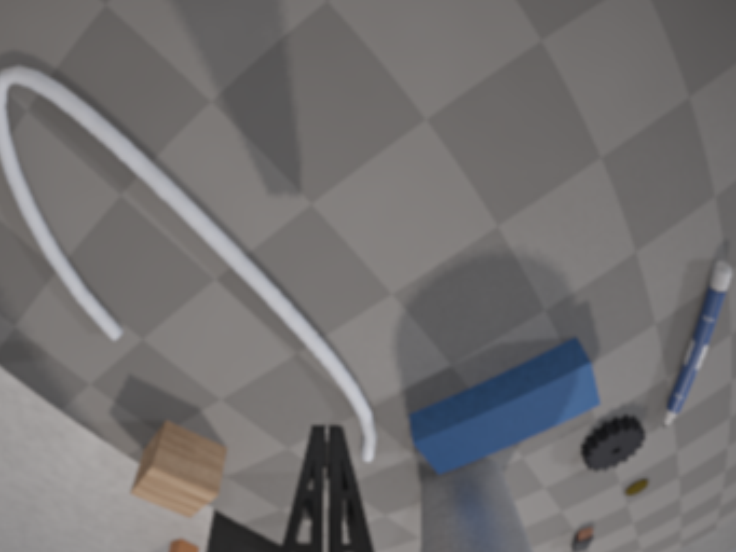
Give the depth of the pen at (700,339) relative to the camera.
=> 19.9 cm
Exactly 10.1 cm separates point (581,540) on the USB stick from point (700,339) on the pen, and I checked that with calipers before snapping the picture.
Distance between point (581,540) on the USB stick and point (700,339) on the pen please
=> 10.1 cm
